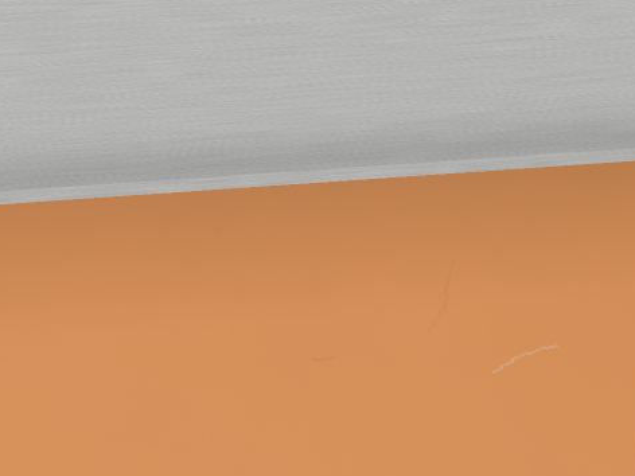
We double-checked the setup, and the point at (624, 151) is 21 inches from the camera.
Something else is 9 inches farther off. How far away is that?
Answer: Going by the figure you gave, it's 30 inches.
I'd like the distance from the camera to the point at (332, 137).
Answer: 19.8 inches from the camera.
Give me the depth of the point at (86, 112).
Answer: The depth is 18.6 inches.
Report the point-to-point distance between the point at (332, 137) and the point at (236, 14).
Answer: It comes to 2.8 inches.
